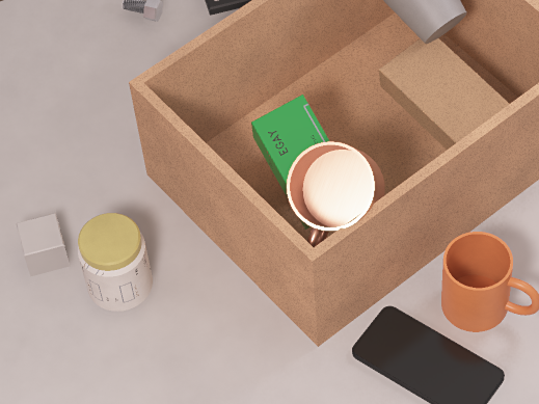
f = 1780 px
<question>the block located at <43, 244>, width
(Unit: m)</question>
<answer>0.04 m.</answer>
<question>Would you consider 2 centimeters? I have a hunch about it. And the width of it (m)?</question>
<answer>0.04 m.</answer>
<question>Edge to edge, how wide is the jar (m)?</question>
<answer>0.07 m.</answer>
